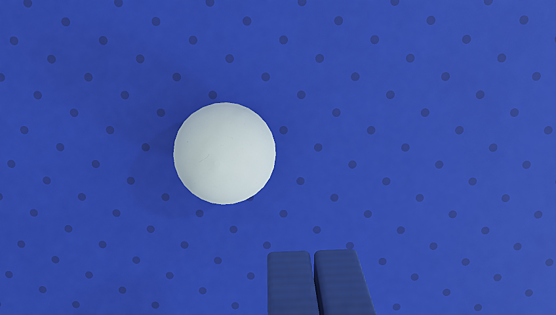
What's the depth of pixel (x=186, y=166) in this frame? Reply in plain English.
Somewhere near 15.7 centimeters.
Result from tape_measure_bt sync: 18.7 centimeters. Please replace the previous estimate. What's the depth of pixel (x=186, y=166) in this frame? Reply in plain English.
The stated value is 18.7 centimeters.
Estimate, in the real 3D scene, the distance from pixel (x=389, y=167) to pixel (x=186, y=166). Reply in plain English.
I get 10.7 centimeters.
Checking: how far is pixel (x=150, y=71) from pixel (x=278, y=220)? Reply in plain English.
I get 10.2 centimeters.
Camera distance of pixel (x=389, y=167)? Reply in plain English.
It's 22.9 centimeters away.
